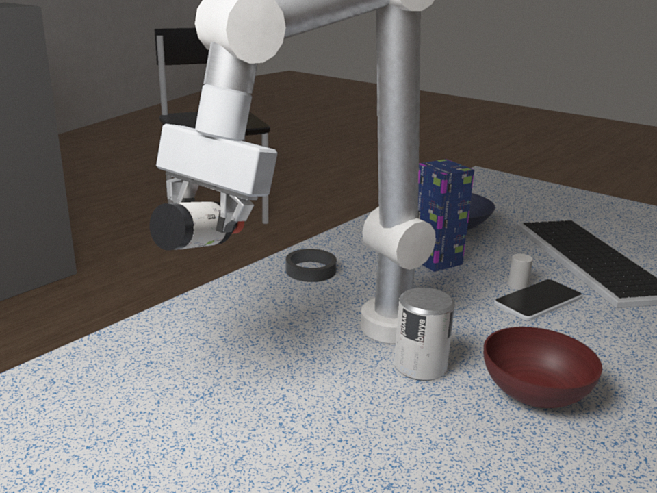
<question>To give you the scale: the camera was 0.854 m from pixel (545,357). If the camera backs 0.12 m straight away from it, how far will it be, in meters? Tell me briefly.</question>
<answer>That comes to 0.974 m.</answer>
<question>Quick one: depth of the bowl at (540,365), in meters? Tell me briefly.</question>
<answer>The depth is 0.851 m.</answer>
